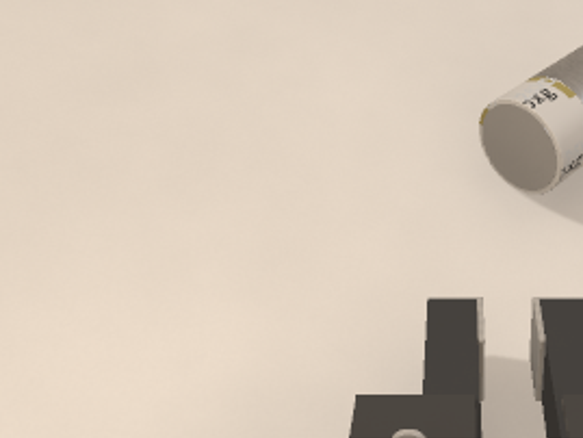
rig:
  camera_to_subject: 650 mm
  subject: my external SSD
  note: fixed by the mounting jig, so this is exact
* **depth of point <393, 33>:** 227 mm
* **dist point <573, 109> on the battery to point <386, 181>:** 48 mm
